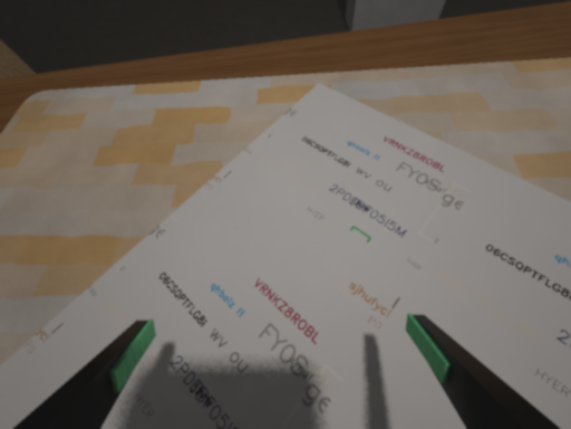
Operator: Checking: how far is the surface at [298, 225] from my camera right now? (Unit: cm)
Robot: The surface at [298, 225] sits about 13.4 cm away.
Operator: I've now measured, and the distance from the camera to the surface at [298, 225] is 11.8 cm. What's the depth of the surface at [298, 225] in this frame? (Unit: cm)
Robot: 11.8 cm from the camera.
